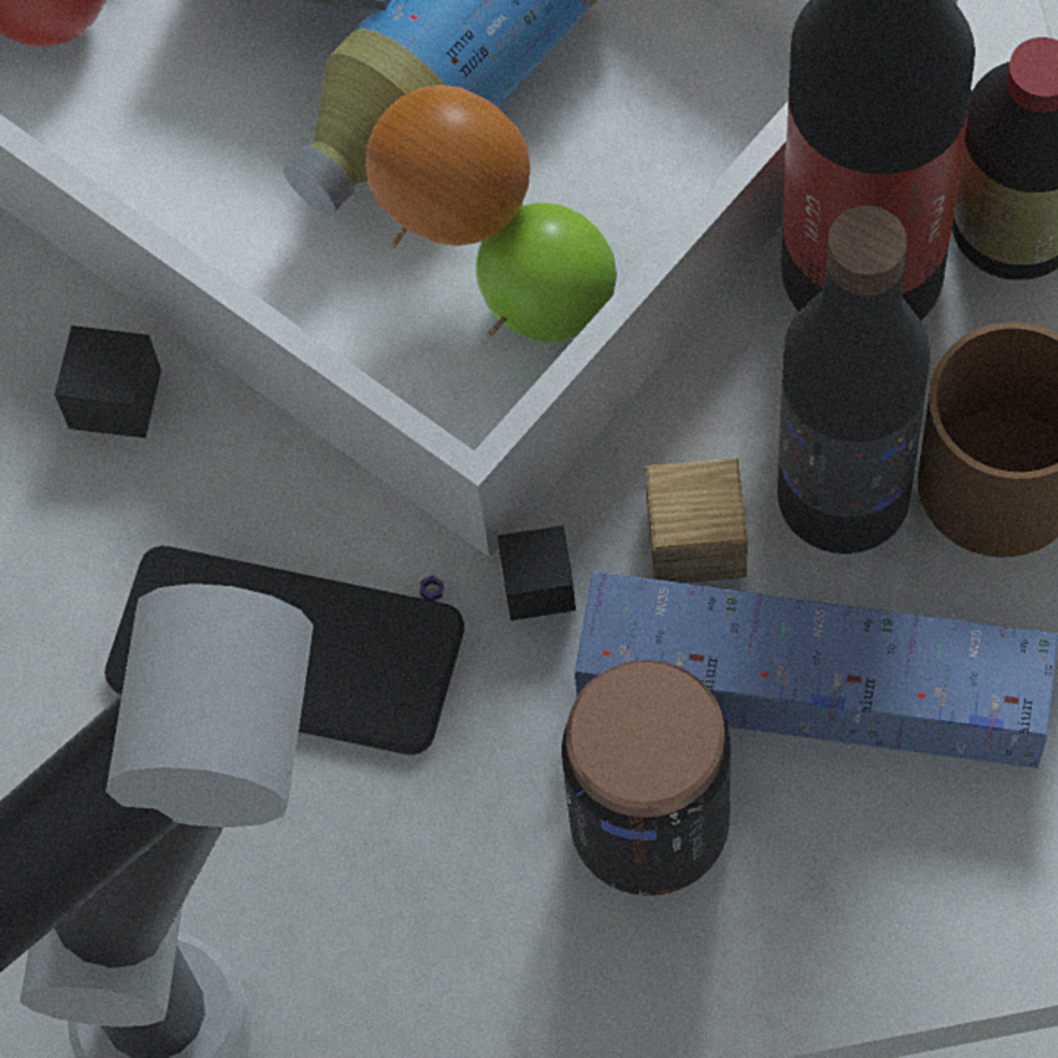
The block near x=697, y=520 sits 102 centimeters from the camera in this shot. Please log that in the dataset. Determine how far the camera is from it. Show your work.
Depth = 102.0 cm (as stated)
No estimate is needed, so the answer is 102.0 cm.
